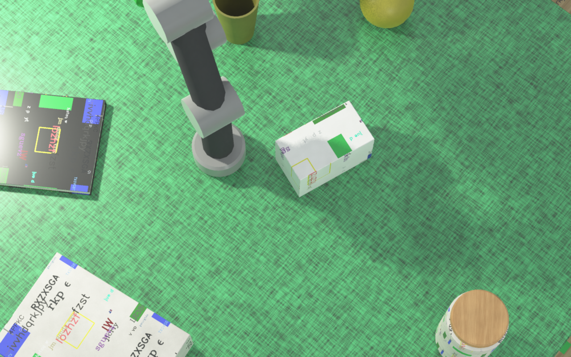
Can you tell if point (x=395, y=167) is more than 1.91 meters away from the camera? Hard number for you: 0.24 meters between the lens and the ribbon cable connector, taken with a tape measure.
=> No.
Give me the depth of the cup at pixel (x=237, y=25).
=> ~1.64 meters.
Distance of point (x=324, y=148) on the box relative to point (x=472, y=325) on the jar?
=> ~0.33 meters.
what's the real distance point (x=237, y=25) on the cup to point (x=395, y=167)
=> ~0.31 meters.
